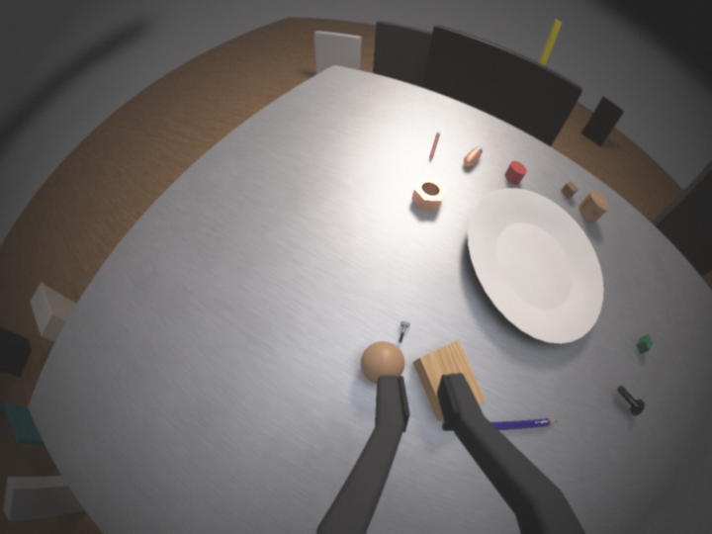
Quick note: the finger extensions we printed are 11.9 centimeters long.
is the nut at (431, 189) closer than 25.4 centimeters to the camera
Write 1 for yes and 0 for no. 0
